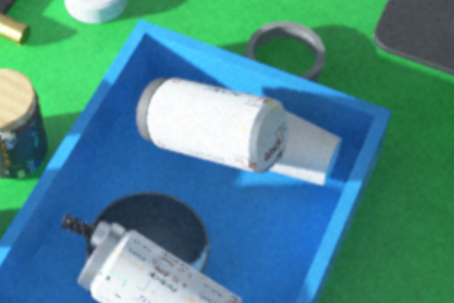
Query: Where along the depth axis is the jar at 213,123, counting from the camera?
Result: The jar at 213,123 sits about 104.7 centimeters away.
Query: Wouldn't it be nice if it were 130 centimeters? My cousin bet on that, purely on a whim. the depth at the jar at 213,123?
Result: Its depth is about 104.7 centimeters.
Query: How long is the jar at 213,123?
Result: Approximately 15.8 centimeters.
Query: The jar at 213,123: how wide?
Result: Probably around 7.3 centimeters.
